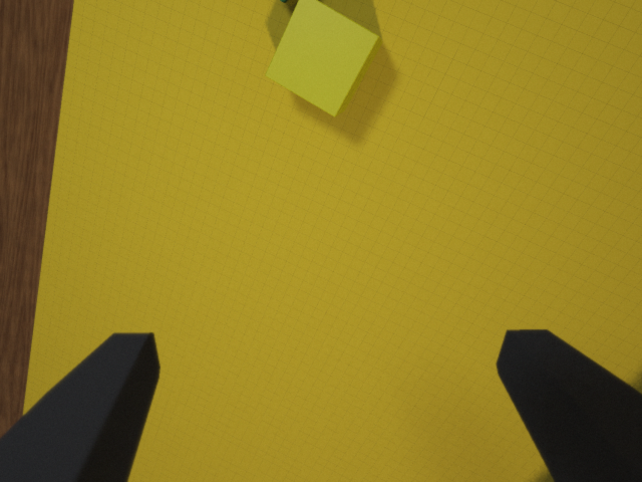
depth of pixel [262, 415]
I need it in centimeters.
50.4

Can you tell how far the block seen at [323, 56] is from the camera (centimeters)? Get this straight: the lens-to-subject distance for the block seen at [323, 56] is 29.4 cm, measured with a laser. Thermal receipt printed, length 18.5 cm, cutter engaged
29.4

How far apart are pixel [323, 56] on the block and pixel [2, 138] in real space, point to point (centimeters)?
134.7

